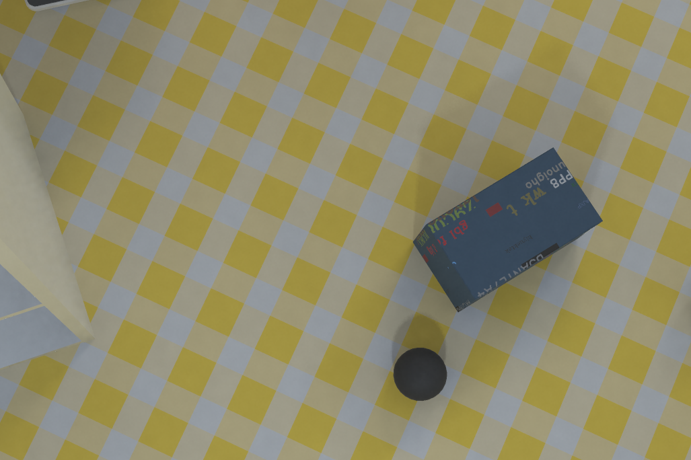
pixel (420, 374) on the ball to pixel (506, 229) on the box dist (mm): 132
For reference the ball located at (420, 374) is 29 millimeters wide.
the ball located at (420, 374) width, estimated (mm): 29
